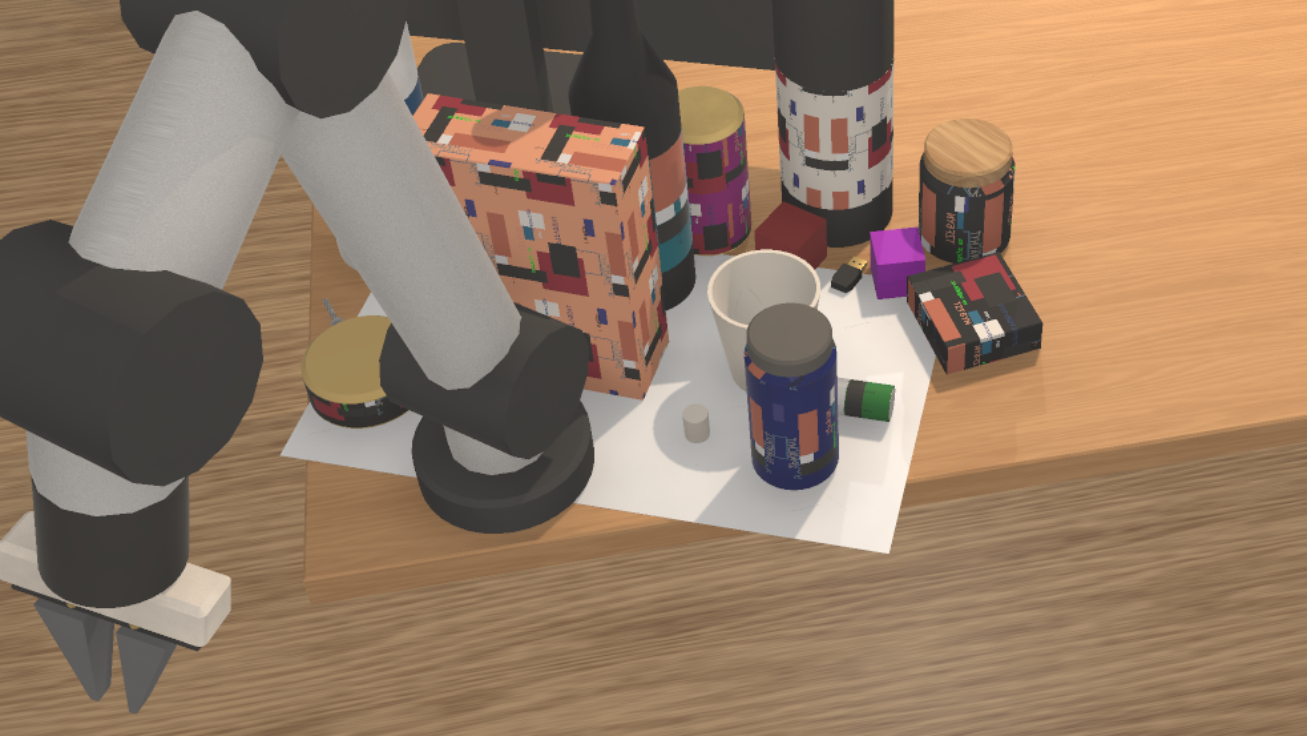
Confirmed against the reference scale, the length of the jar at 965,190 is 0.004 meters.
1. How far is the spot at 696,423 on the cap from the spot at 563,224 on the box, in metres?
~0.17 meters
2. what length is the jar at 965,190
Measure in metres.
It looks closer to 0.11 meters, so I'd double-check that 0.004 meters.
